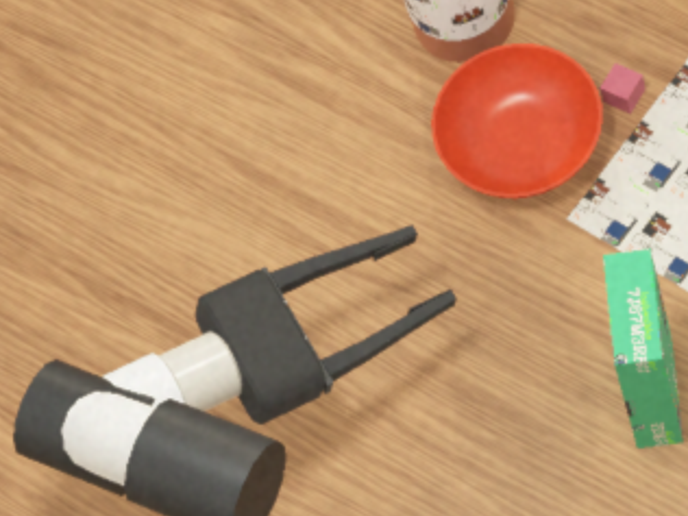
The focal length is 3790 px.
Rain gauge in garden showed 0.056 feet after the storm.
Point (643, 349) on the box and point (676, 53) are 1.3 feet apart.
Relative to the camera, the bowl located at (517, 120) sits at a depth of 10.4 feet.
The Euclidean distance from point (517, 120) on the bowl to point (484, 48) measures 0.2 feet.
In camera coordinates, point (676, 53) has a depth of 10.4 feet.
